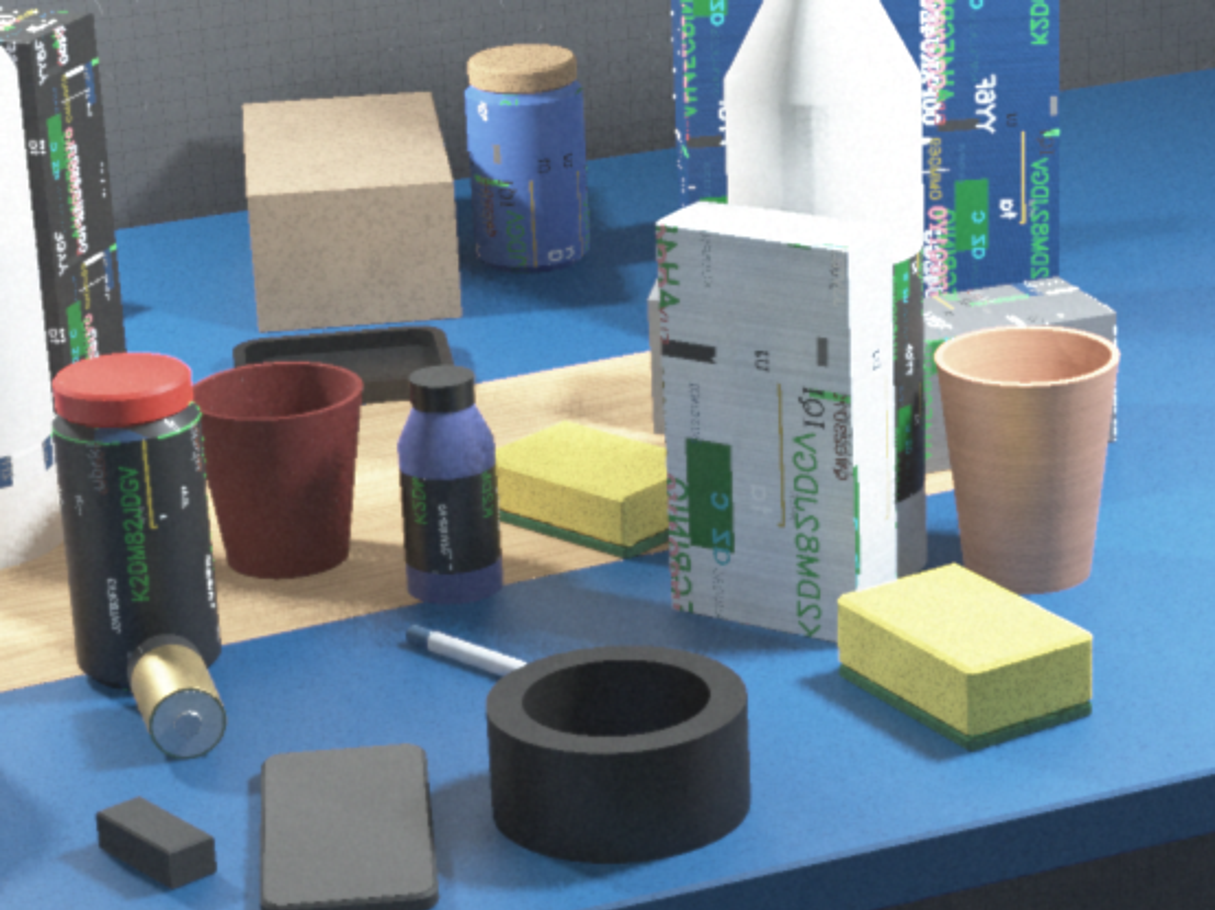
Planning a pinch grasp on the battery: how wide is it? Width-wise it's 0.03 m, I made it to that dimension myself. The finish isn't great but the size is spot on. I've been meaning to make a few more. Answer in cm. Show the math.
Physical span = 3.0 cm (as stated)
Answer: 3.0 cm
